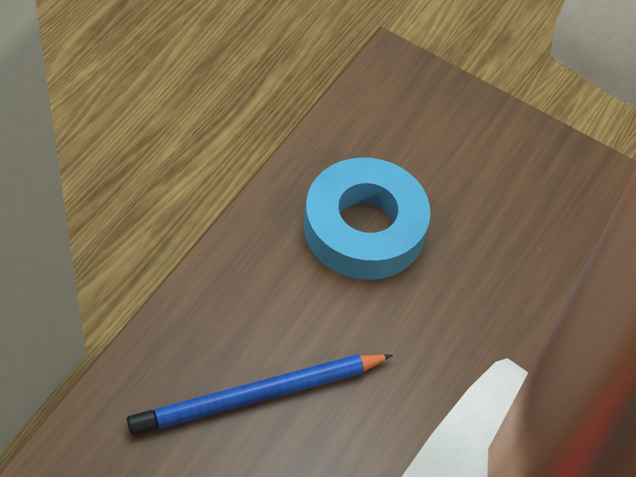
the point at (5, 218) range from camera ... 117.1 centimeters
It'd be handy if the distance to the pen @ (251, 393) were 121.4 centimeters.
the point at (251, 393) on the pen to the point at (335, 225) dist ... 10.4 centimeters
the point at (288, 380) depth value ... 66 centimeters
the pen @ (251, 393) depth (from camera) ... 65.5 centimeters
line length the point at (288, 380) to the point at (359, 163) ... 13.4 centimeters
